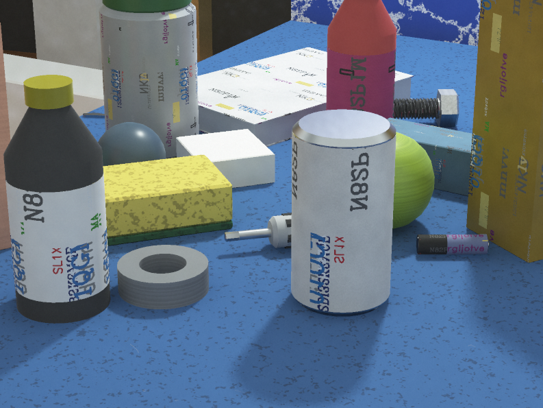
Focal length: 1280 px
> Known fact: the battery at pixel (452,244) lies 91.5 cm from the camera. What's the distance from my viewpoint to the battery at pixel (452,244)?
91.5 cm, as you mentioned.
